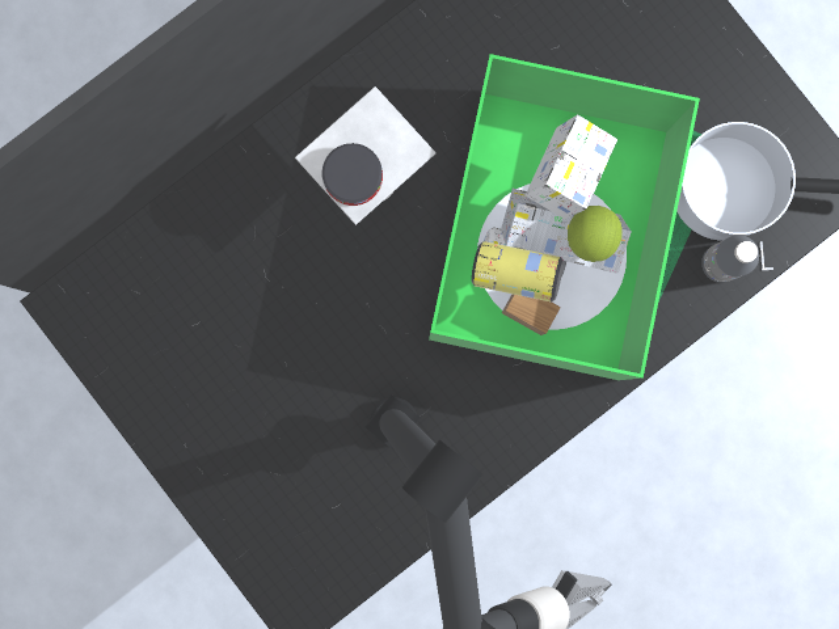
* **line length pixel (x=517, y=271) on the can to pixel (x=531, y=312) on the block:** 0.4 feet.
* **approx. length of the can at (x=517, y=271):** 0.4 feet.
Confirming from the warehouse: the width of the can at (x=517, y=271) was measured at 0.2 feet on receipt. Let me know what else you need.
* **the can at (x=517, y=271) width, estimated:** 0.2 feet.
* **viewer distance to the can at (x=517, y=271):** 5.9 feet.
